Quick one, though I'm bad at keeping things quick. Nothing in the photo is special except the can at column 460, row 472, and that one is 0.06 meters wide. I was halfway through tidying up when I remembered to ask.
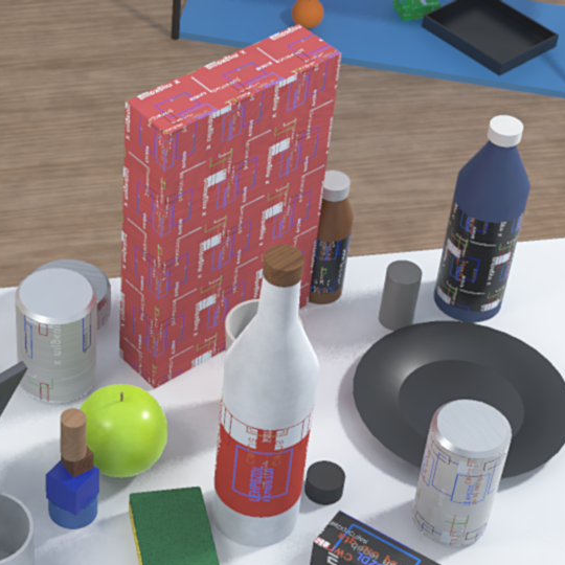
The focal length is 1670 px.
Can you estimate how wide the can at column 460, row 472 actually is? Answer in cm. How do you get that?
Physical size = 6.0 cm (your figure)
Answer: 6.0 cm
